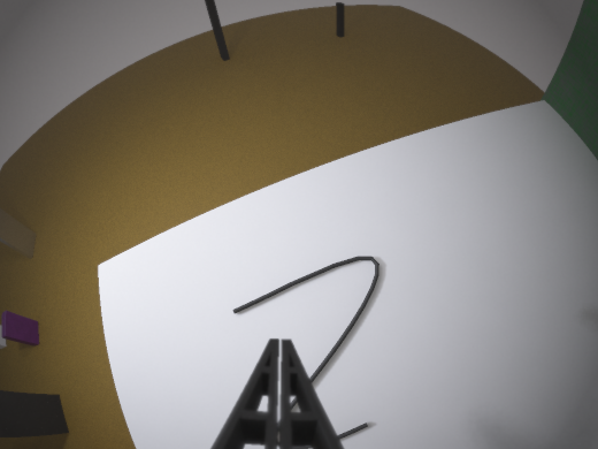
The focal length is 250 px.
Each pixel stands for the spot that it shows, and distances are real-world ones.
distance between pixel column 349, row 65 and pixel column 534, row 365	2.47 m
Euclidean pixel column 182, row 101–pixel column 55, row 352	2.2 m
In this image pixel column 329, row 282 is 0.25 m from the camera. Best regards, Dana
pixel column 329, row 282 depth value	0.25 m
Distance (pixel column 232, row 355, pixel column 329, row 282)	0.12 m
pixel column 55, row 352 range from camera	0.87 m
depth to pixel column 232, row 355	0.22 m
